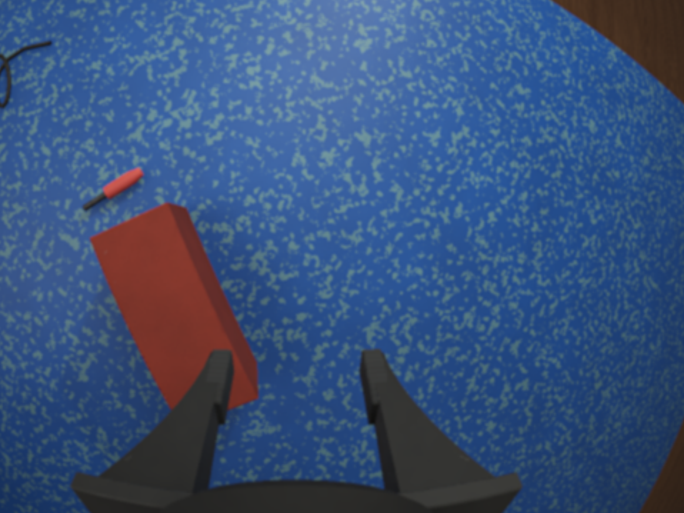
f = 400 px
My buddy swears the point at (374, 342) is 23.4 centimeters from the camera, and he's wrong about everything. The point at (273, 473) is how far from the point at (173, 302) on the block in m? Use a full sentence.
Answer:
As the crow flies, the point at (173, 302) on the block to the point at (273, 473) is 0.15 m.
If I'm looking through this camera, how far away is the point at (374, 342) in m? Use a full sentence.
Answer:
The point at (374, 342) has a depth from the camera of 0.249 m.
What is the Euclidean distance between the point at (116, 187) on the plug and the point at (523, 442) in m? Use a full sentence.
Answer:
Going straight from the point at (116, 187) on the plug to the point at (523, 442) covers 0.348 m.
